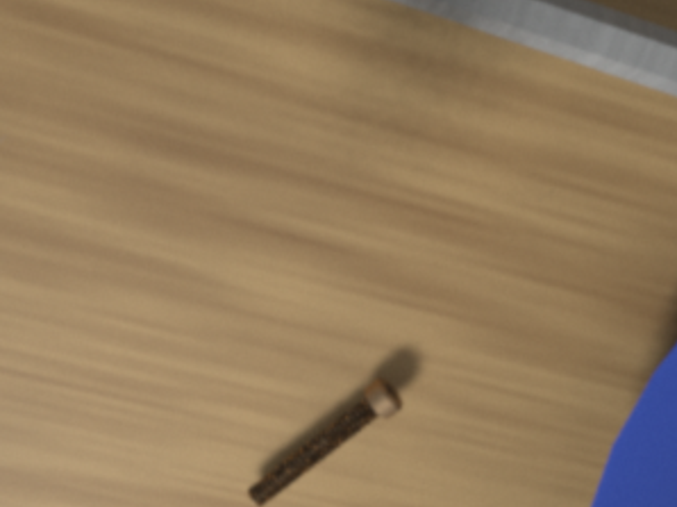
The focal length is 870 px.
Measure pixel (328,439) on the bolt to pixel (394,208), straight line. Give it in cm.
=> 4.9 centimetres
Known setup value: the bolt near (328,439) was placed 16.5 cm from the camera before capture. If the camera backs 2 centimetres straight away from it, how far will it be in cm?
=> 18.5 centimetres
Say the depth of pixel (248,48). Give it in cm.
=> 14.4 centimetres
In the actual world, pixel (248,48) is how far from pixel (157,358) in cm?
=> 6.1 centimetres
